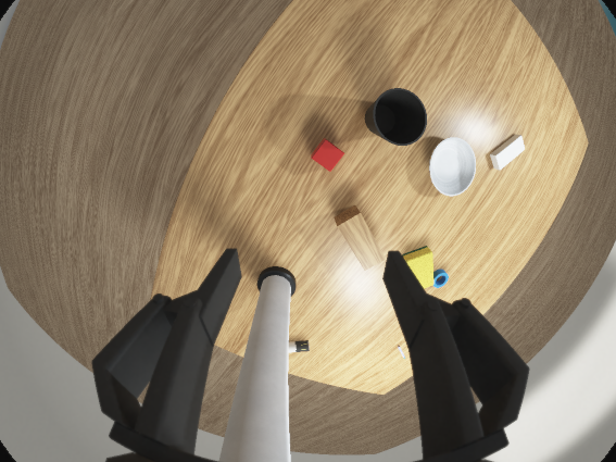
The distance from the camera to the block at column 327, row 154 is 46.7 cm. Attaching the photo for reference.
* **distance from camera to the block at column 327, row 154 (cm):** 46.7
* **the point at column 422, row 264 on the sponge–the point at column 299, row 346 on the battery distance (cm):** 48.6
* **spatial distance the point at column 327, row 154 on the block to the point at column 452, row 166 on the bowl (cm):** 34.7
